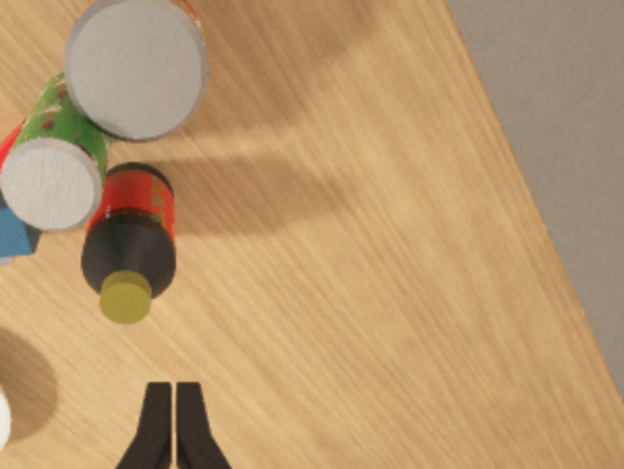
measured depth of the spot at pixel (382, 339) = 57 cm
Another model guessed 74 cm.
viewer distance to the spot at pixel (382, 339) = 57 cm
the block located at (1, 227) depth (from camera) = 40 cm
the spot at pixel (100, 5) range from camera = 29 cm
